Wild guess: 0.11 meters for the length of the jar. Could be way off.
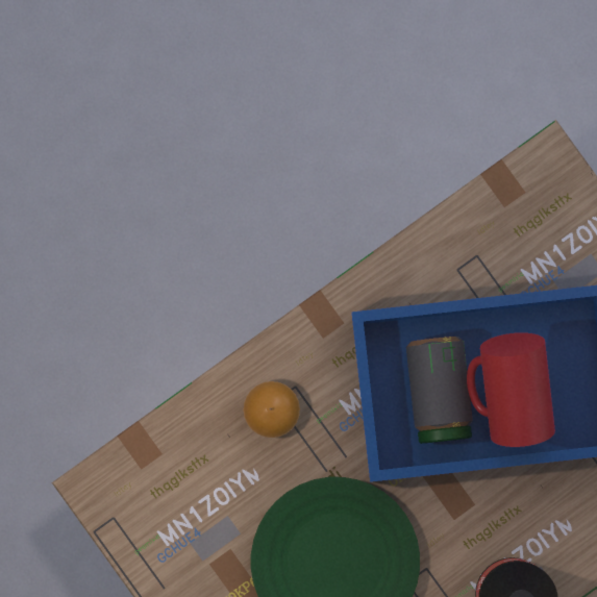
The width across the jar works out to 0.07 meters.
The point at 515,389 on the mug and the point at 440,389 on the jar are 0.11 meters apart.
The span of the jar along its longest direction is 0.12 meters.
